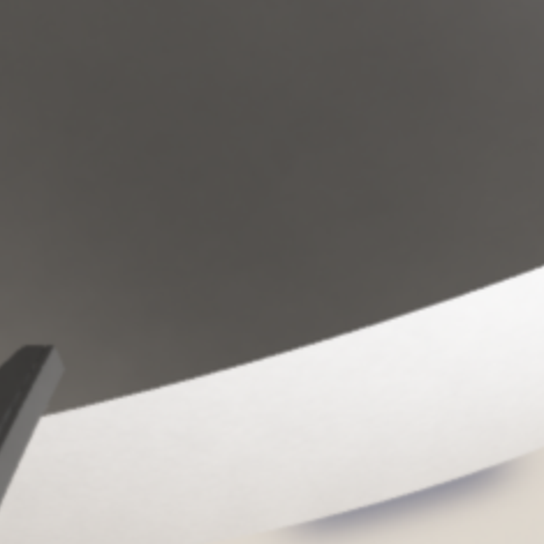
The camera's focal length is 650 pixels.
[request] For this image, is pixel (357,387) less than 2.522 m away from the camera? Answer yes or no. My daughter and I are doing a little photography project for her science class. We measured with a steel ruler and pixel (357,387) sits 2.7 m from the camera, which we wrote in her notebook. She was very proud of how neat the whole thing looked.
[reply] No.
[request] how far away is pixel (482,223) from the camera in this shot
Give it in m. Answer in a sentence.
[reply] The camera is separated from pixel (482,223) by 0.477 m.
